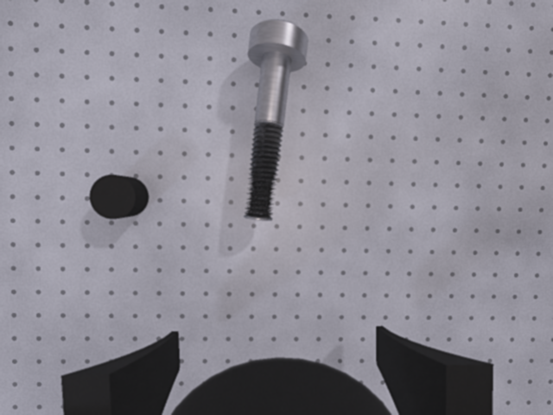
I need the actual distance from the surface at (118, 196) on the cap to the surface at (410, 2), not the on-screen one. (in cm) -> 14.7 centimetres
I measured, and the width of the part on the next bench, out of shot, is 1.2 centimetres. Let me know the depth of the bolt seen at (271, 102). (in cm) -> 10.4 centimetres
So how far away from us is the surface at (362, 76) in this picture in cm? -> 12.2 centimetres
